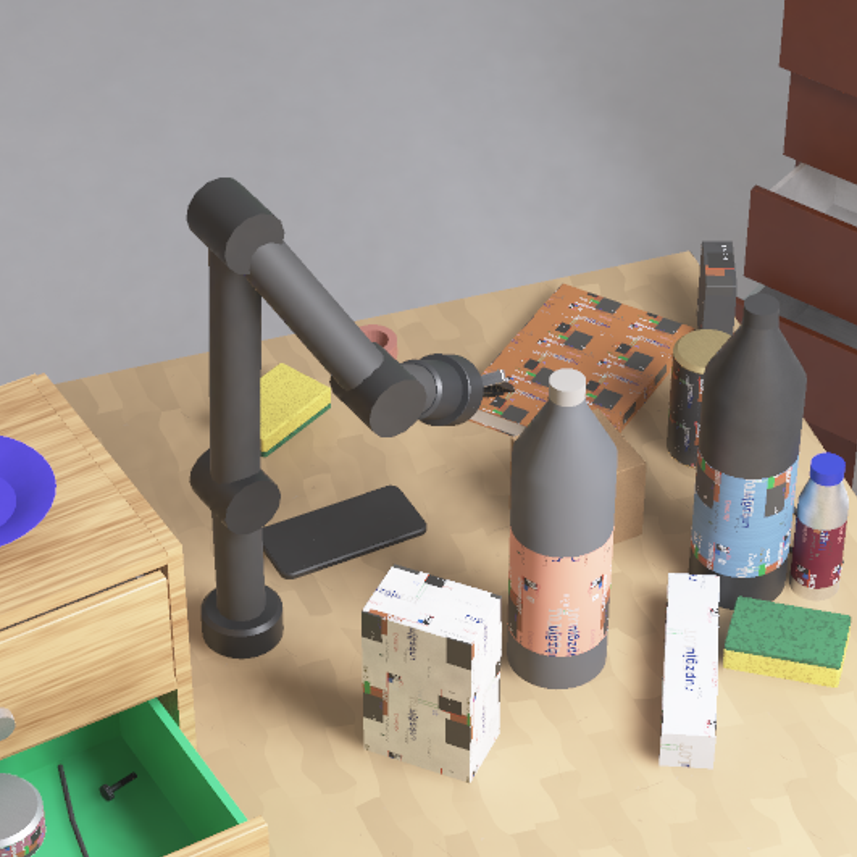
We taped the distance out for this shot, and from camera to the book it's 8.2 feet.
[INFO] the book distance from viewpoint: 8.2 feet
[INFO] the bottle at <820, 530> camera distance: 7.4 feet
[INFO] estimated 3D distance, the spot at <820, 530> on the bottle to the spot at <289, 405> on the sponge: 1.5 feet
